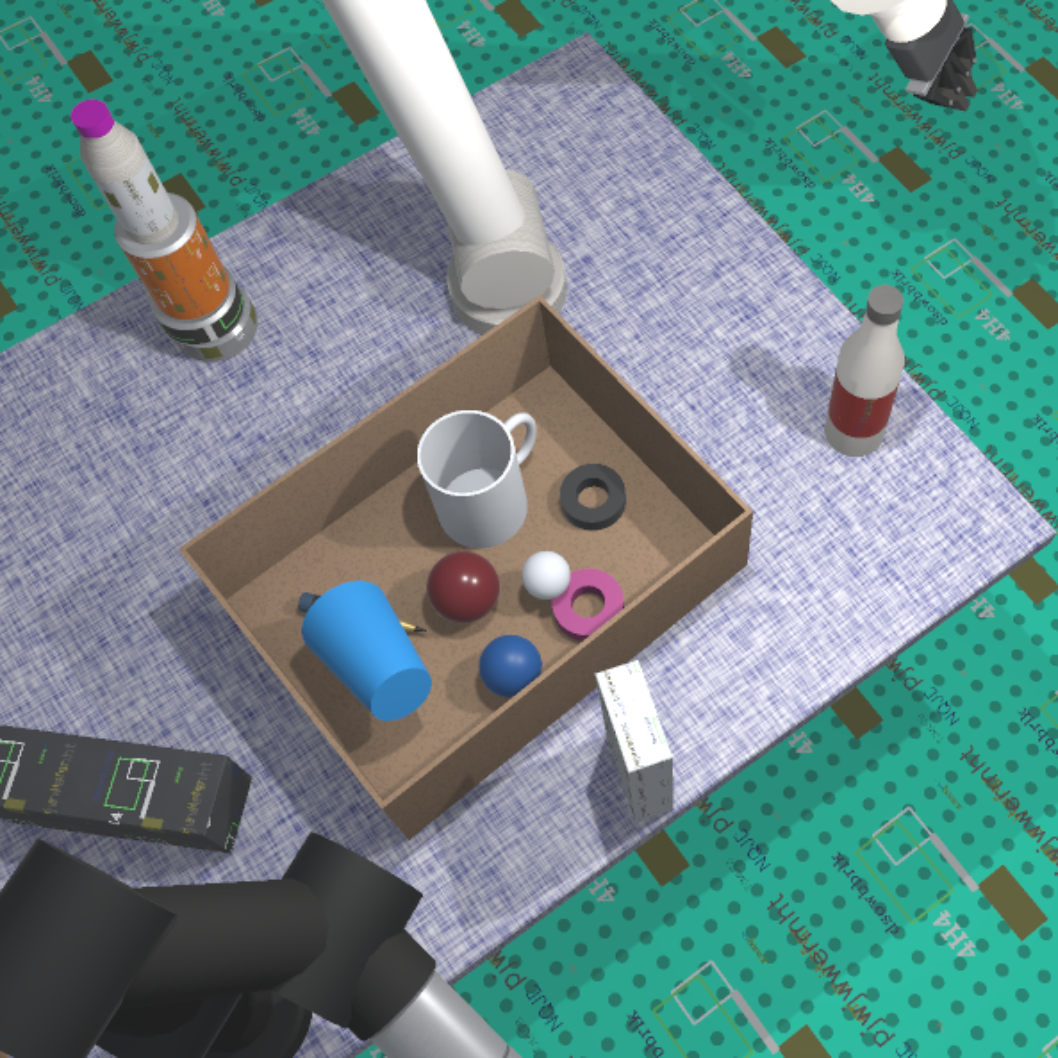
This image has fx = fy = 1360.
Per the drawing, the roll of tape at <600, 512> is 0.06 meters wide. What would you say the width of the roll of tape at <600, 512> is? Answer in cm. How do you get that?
True size ≈ 6.0 cm (from the question)
There's nothing to calculate: the width is 6.0 cm.
